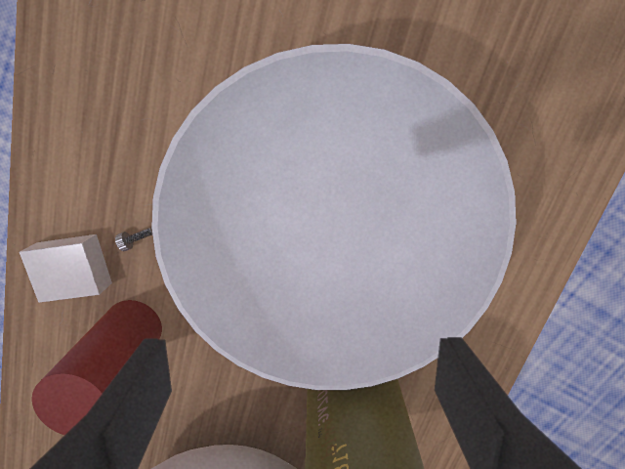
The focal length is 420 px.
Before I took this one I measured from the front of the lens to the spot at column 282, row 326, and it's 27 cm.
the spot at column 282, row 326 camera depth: 27 cm.
